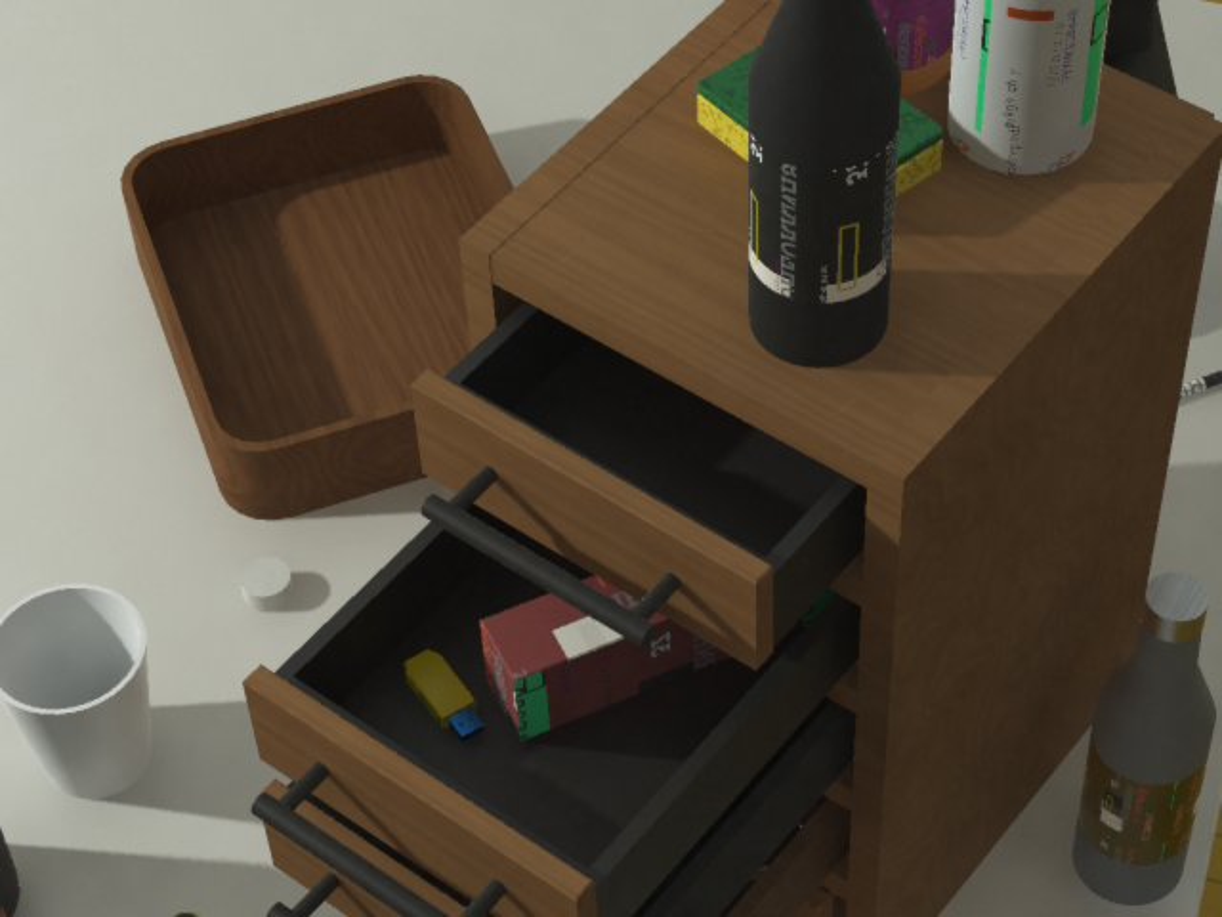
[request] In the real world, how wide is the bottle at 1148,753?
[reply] 6 centimetres.
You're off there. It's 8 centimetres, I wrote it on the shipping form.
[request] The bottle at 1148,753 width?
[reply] 8 centimetres.
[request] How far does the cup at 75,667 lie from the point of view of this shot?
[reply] 217 centimetres.
